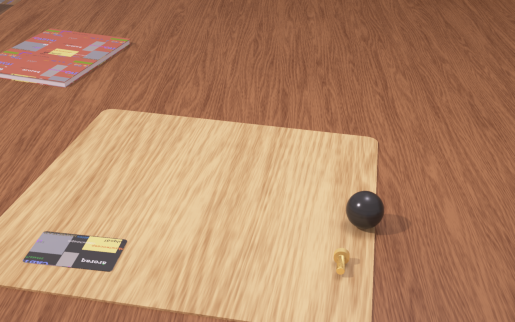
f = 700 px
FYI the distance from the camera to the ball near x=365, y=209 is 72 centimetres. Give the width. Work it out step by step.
Depth = 72.0 cm (from the question)
Edges: (345, 209), (384, 209)
Apparent span = 384 - 345 = 39 px
True span = depth * apparent span / focal length = 72.0 * 39 / 700 = 4.0 cm
